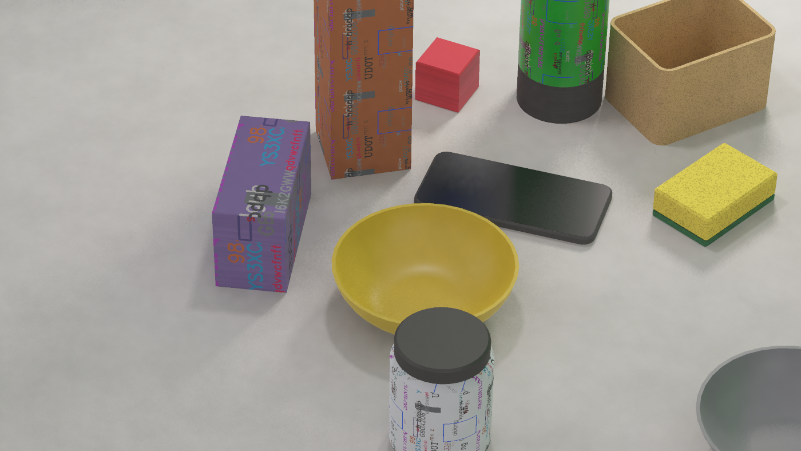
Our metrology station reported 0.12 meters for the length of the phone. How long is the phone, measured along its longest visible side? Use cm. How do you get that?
Actual size = 12.0 cm (as stated)
Answer: 12.0 cm
